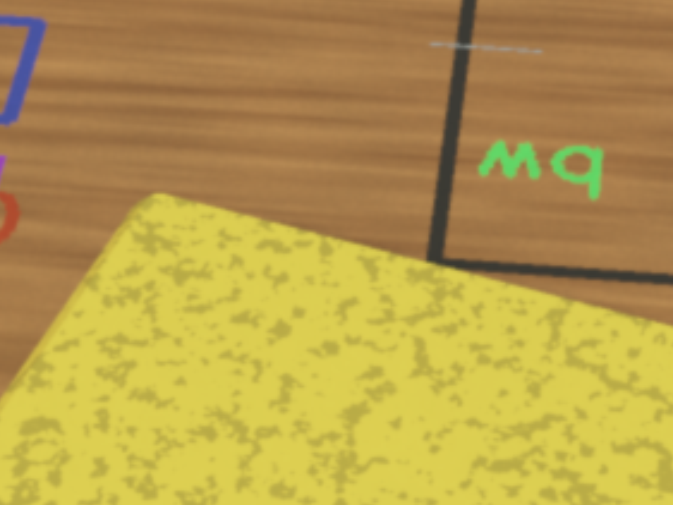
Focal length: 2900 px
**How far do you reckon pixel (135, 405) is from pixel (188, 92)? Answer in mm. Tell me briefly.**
roughly 91mm

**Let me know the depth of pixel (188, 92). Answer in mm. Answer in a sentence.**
The camera is 388mm from pixel (188, 92).

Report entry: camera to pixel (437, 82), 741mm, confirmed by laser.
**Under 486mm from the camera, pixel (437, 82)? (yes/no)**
No

